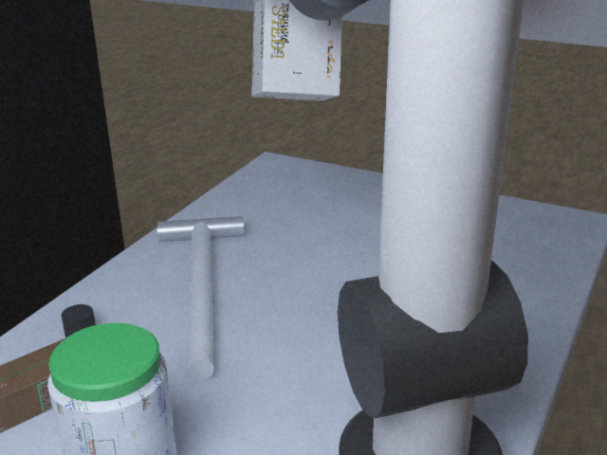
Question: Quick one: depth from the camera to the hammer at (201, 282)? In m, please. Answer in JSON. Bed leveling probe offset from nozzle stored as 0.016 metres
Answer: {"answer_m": 0.886}

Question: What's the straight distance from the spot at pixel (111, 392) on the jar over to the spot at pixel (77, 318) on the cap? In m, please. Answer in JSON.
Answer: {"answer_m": 0.278}

